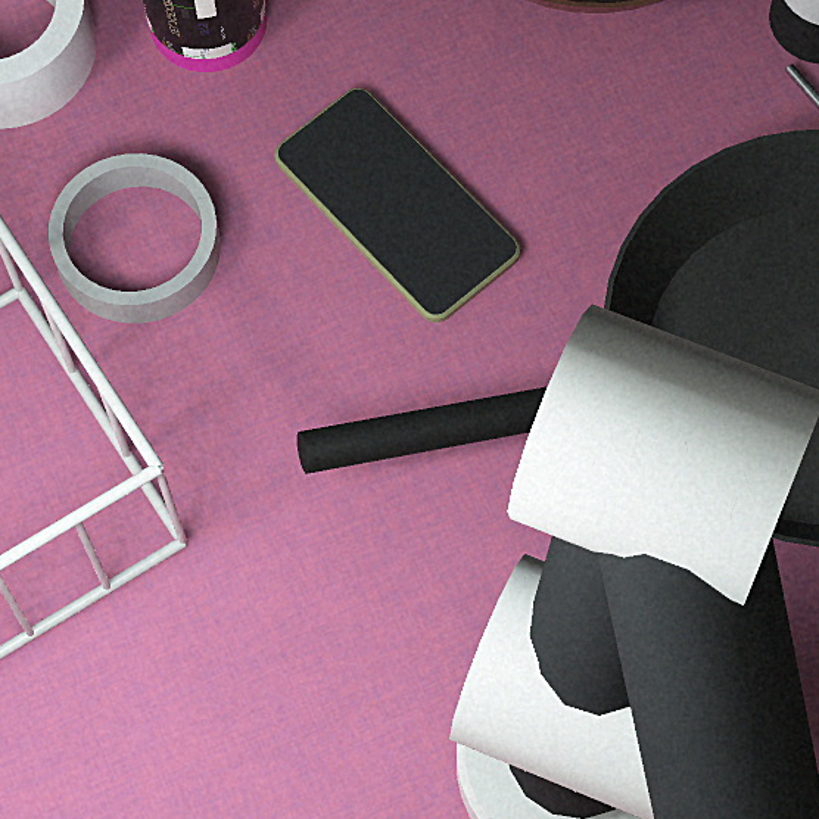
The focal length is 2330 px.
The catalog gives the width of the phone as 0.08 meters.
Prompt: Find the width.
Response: Edge to edge, the phone spans 0.08 meters.

